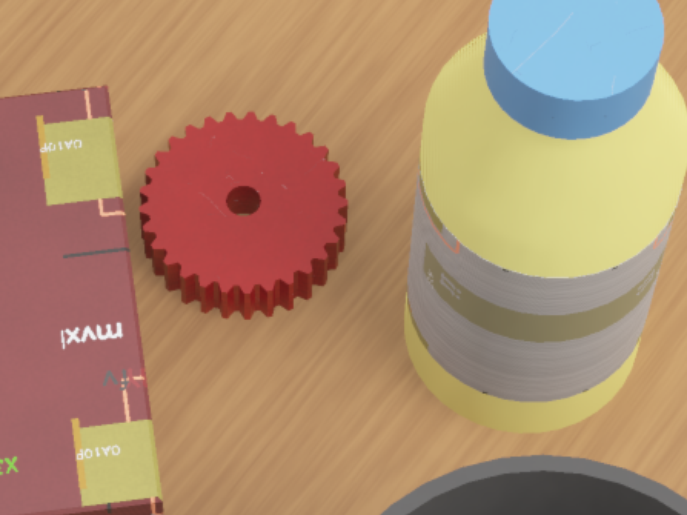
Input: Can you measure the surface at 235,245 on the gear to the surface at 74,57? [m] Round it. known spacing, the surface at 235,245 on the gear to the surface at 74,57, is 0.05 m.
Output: 0.05 m.
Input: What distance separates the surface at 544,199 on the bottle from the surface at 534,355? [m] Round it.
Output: 0.04 m.
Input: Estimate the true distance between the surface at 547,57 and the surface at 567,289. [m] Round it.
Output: 0.04 m.
